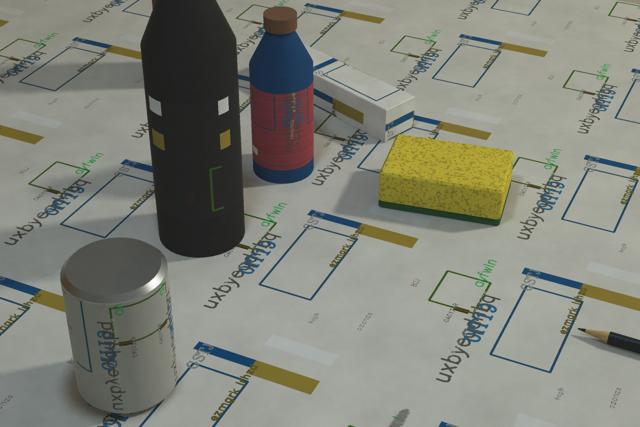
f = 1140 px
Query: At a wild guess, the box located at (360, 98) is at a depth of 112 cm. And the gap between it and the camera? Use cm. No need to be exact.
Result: 114 cm
